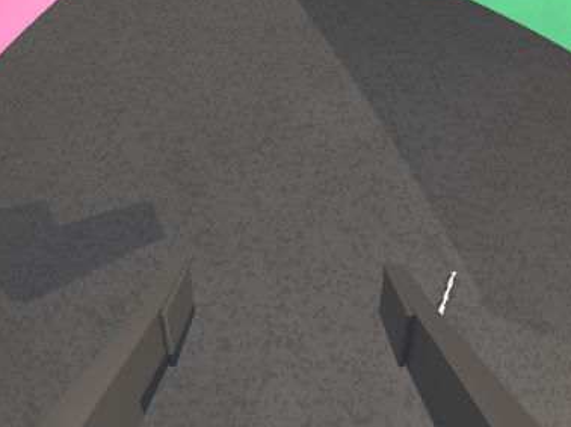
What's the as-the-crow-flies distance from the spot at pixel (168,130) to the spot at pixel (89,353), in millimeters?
193
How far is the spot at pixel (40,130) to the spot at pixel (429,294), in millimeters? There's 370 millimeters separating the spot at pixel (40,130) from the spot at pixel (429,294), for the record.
370
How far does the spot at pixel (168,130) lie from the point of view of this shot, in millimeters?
338
